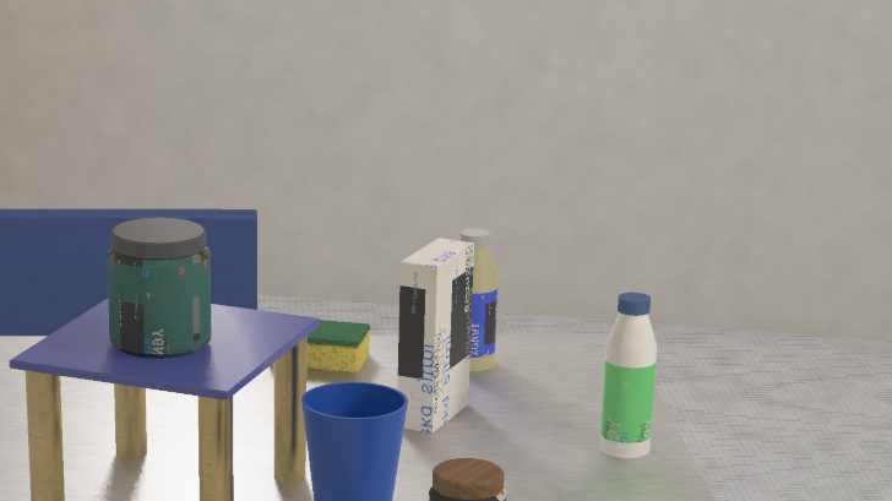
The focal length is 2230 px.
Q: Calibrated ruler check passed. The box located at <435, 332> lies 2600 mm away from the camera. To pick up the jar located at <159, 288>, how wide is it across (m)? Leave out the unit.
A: 0.1
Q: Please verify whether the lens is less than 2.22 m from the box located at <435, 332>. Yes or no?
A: no
